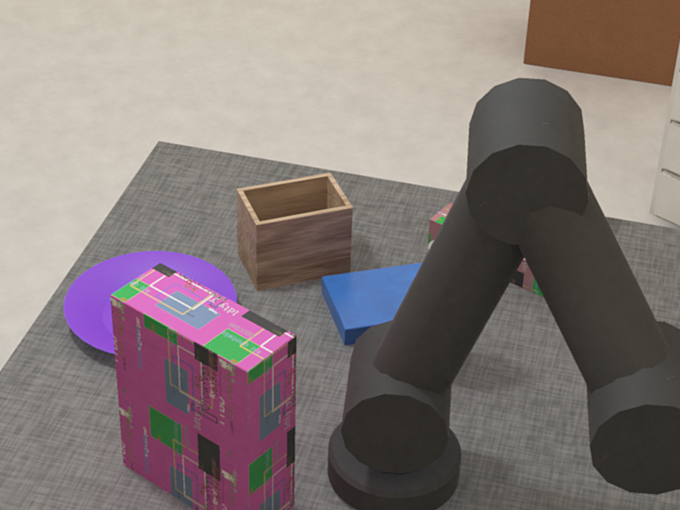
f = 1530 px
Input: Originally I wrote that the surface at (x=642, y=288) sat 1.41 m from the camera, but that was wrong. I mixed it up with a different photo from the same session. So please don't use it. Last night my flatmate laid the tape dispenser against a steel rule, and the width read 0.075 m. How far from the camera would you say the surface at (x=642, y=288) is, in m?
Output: It's roughly 1.71 m from the lens.
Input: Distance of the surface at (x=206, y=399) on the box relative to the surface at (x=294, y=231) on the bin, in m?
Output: About 0.38 m, straight-line.
